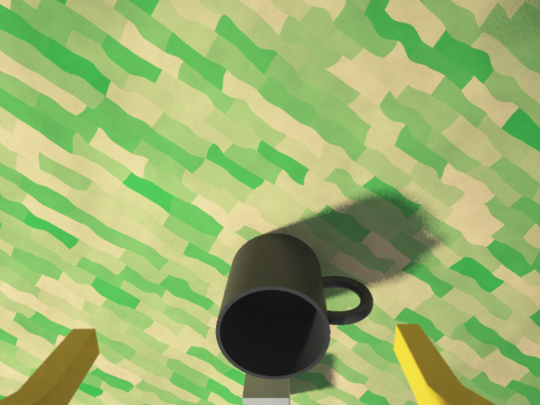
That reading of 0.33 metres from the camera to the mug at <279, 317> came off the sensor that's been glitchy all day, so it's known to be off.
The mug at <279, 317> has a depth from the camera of 0.355 metres.
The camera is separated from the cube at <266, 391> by 0.359 metres.
